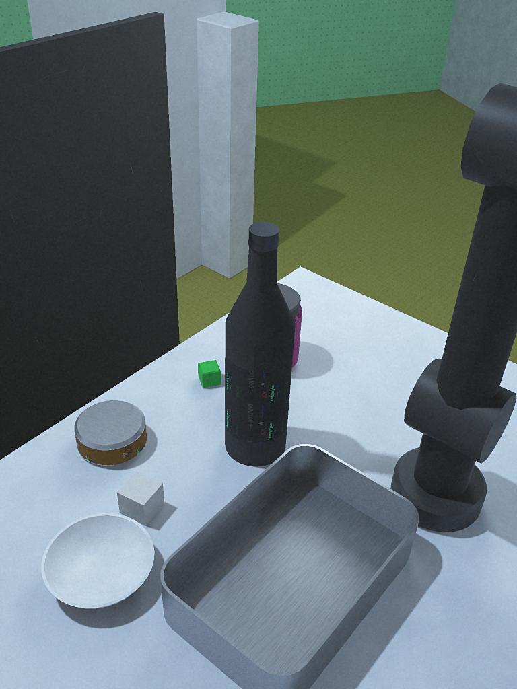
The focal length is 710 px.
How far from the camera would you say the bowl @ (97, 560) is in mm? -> 737 millimetres.
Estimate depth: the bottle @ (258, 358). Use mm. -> 749 millimetres.
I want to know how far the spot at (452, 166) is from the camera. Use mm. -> 3530 millimetres.
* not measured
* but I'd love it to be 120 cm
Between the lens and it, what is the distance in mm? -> 3530 millimetres.
